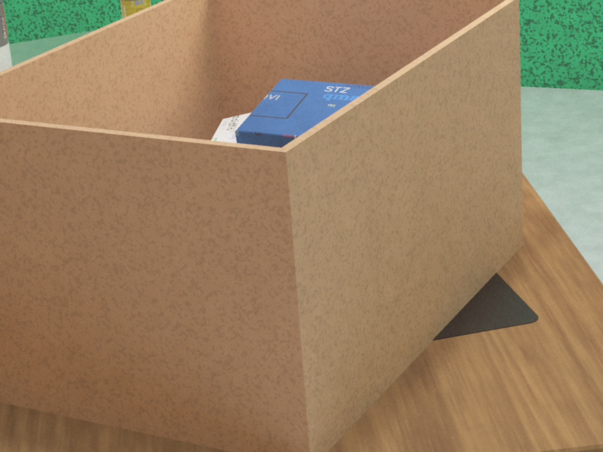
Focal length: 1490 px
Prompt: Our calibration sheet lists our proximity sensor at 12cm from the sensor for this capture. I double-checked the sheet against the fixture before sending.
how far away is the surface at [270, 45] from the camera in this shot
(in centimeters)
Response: about 133.9cm

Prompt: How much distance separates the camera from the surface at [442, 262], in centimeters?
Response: about 113.6cm

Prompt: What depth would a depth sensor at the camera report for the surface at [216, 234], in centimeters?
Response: about 94.2cm

